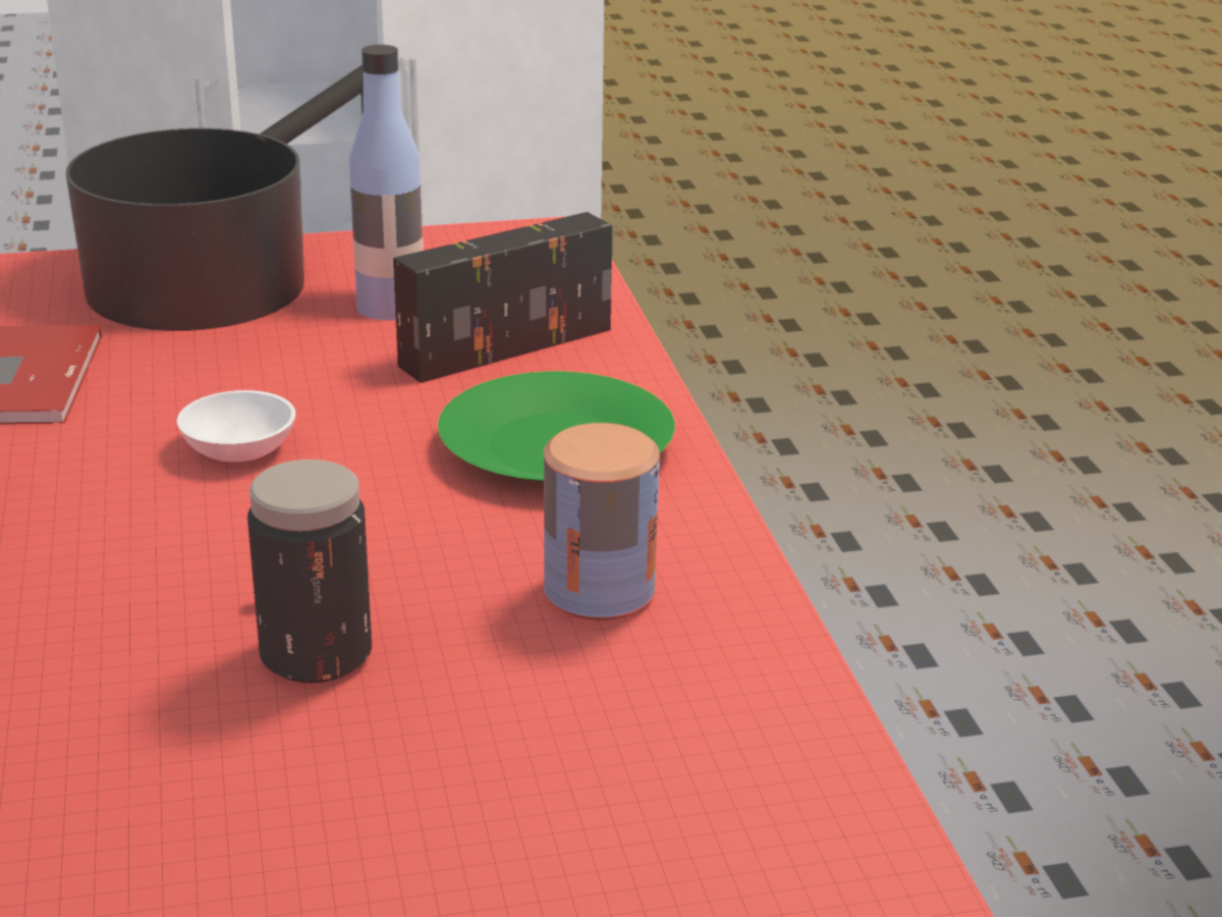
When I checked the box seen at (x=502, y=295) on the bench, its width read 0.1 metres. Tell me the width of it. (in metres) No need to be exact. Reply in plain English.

The width across the box seen at (x=502, y=295) works out to 0.1 metres.

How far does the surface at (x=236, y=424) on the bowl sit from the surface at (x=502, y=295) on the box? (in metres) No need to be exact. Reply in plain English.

The direct distance between the surface at (x=502, y=295) on the box and the surface at (x=236, y=424) on the bowl works out to 0.2 metres.

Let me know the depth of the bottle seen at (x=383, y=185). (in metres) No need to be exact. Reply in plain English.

The scene depth at the bottle seen at (x=383, y=185) is 1.5 metres.

